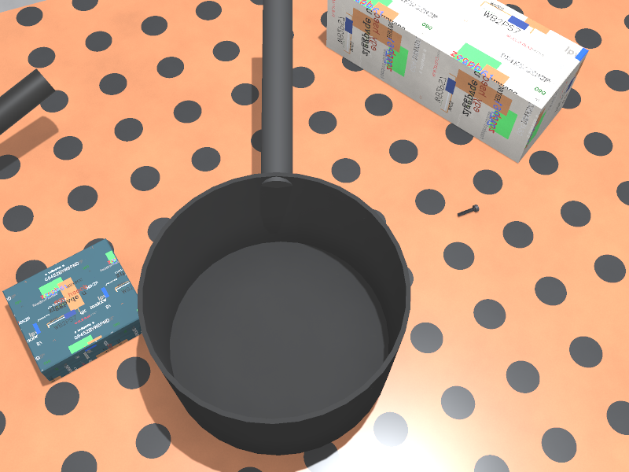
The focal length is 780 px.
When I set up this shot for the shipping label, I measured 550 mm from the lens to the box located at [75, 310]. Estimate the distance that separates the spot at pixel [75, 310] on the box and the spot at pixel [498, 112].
It comes to 352 mm.
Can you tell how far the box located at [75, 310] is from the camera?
You said it's 550 mm.
